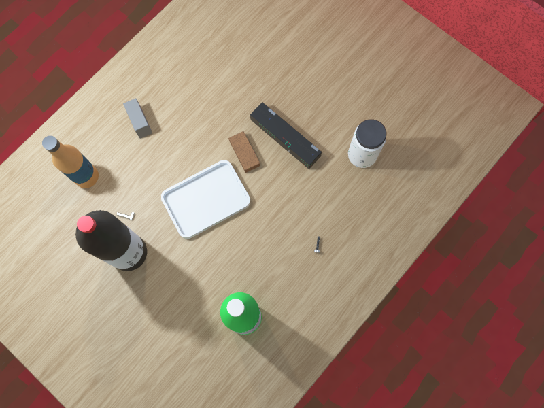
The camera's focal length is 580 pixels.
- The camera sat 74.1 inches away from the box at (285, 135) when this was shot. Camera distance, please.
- The depth of the box at (285, 135) is 74.1 inches.
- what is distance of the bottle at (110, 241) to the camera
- Along the camera's viewing axis, the bottle at (110, 241) is 59.2 inches out.
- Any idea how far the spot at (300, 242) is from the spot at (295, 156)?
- Straight-line distance, the spot at (300, 242) to the spot at (295, 156): 11.2 inches.
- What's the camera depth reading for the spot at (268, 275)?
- The scene depth at the spot at (268, 275) is 71.5 inches.
